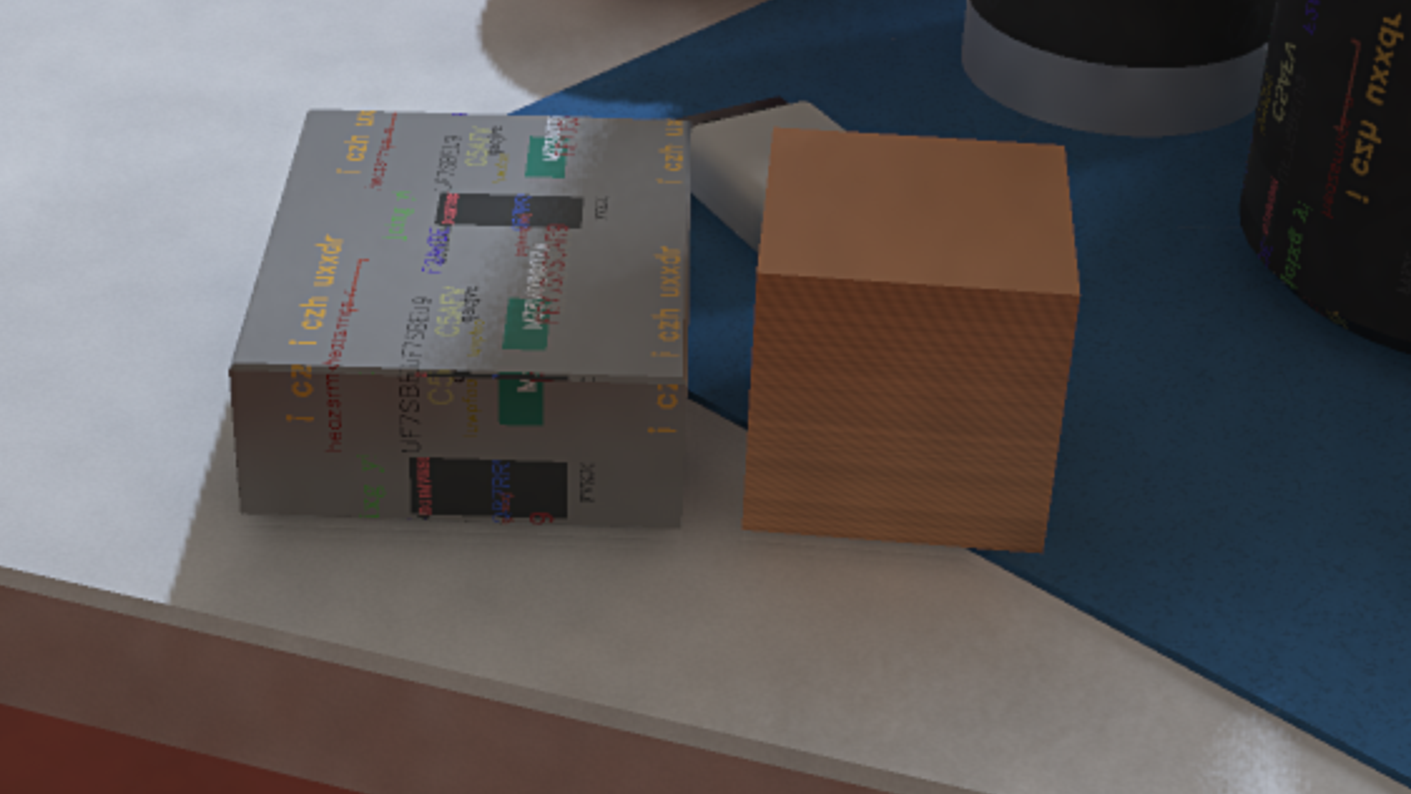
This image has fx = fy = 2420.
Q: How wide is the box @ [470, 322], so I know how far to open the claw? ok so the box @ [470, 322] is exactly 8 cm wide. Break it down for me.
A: True size ~ 8.0 cm (given)
There's nothing to calculate: the width is 8.0 cm.
